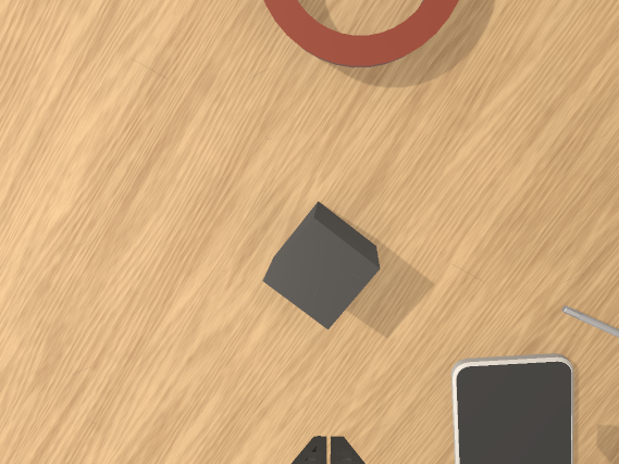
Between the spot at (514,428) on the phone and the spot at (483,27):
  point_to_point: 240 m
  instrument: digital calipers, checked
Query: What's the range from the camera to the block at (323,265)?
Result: 292 mm
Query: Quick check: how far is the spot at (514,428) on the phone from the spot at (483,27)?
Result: It looks closer to 236 mm, so I'd double-check that 240 m.
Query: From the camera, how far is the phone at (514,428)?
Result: 346 mm
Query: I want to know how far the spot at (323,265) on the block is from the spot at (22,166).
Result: 188 mm
